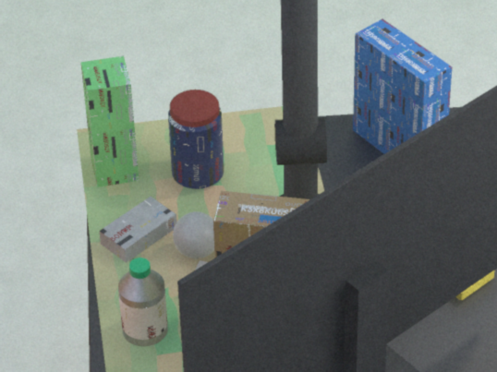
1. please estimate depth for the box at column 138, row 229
2.83 m
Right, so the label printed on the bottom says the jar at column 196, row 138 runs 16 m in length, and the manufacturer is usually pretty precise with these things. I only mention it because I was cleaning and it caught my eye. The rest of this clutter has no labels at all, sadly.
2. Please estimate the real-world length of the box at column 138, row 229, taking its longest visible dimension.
0.11 m
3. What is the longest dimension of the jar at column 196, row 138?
I think there's been a mix-up: it looks like 0.16 m, not 16 m.
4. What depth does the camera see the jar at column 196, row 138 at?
2.86 m
